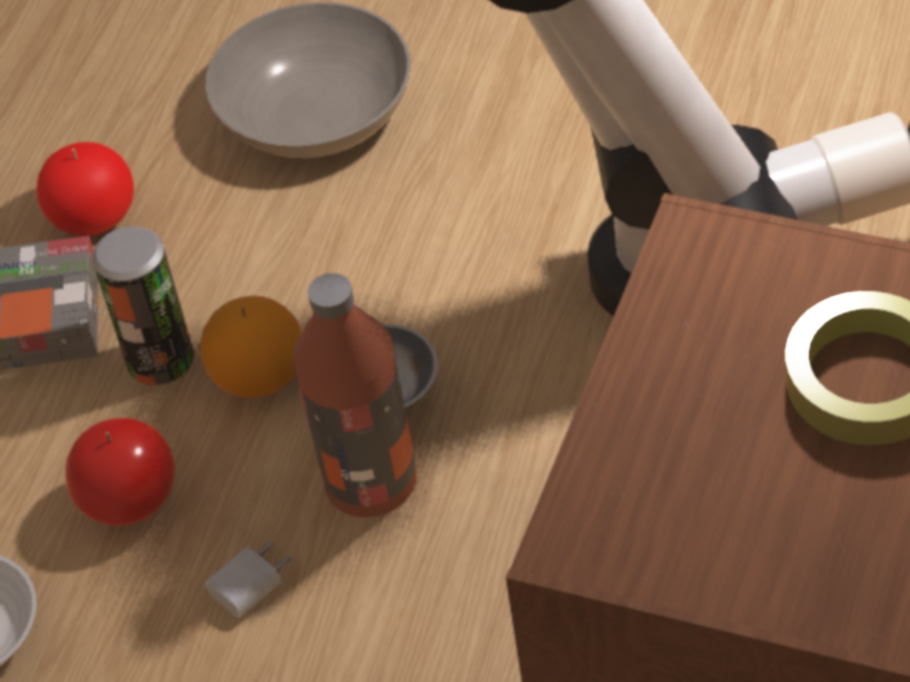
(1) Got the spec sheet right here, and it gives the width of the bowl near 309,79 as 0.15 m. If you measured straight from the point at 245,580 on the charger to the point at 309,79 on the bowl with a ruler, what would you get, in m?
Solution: Straight line: 0.47 m.
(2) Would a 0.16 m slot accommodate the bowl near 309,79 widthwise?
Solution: yes
